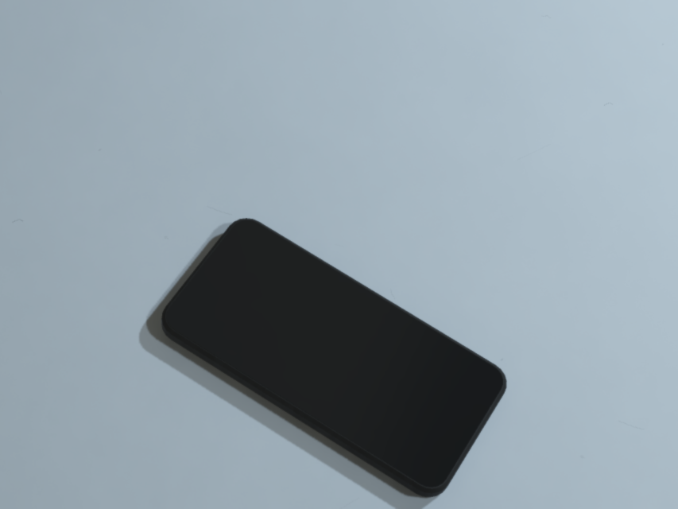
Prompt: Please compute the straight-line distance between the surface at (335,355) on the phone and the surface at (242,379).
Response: Just about 4.1 cm.

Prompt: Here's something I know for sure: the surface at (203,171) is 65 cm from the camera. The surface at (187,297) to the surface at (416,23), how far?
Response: Straight line: 19.6 cm.

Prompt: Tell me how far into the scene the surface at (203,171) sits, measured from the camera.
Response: It's 65 cm away.

